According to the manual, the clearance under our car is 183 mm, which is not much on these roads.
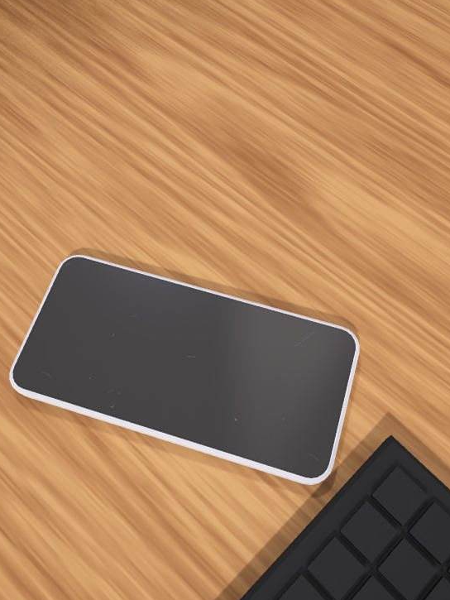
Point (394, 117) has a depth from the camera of 333 mm.
